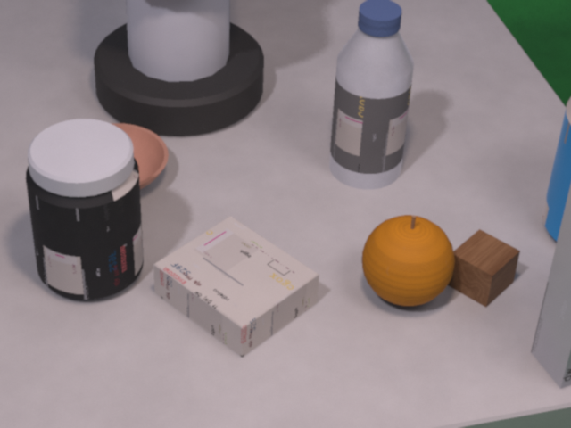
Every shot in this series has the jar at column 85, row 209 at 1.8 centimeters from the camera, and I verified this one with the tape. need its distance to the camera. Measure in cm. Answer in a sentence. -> 1.8 centimeters can't be right. It looks like about 77 centimeters.
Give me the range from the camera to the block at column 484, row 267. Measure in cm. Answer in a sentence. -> It's about 82.3 centimeters away.
